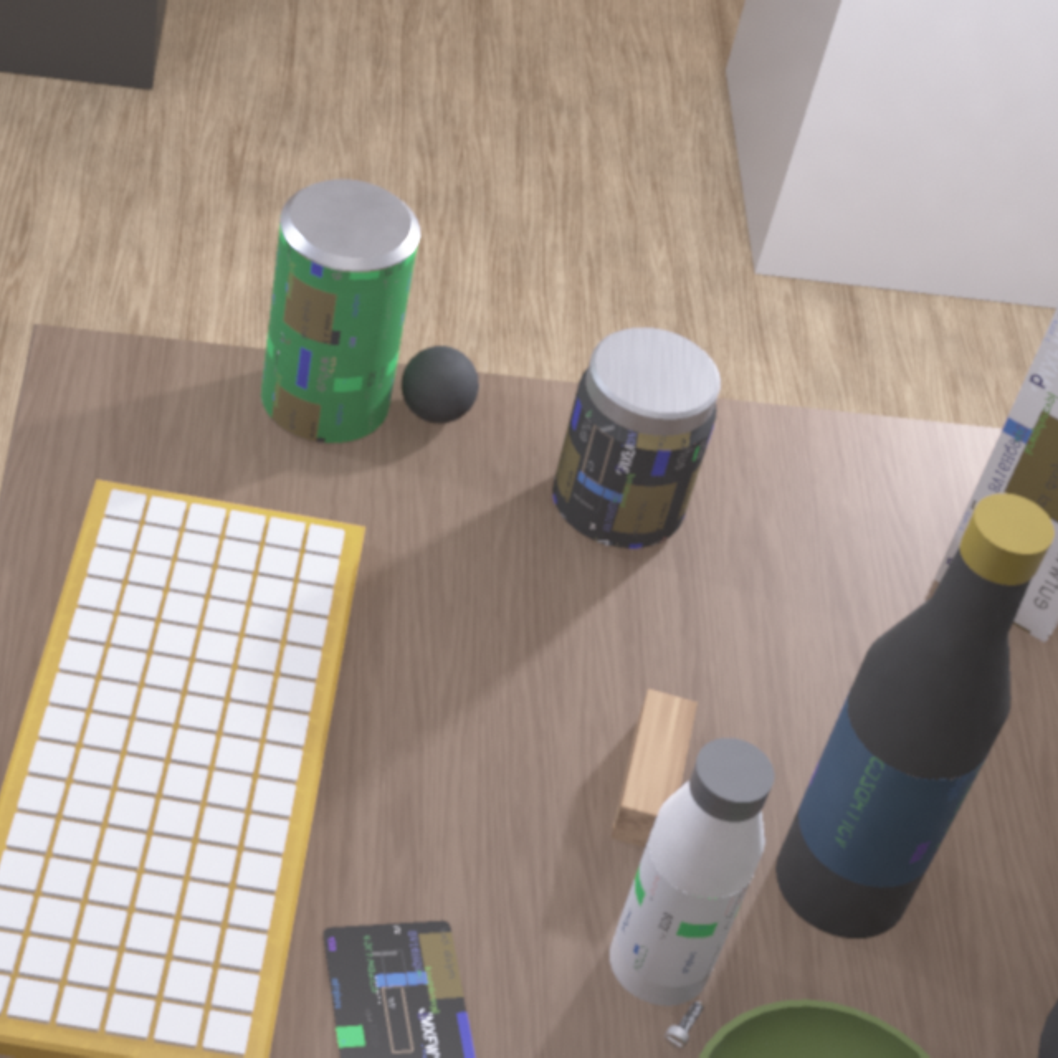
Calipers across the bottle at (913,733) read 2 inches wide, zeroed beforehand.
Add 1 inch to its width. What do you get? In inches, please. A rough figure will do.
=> 3
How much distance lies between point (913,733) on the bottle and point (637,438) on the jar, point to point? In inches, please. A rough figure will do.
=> 8
